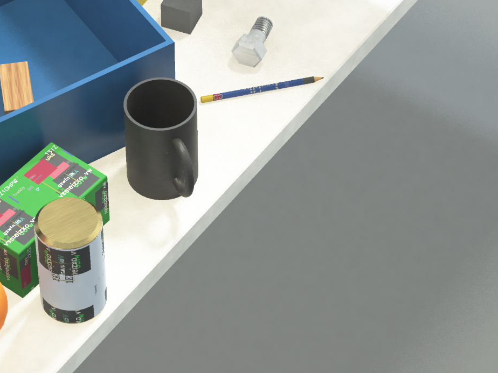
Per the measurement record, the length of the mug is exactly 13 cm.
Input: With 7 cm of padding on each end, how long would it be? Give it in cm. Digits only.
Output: 27
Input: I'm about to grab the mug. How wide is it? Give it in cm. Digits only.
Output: 7
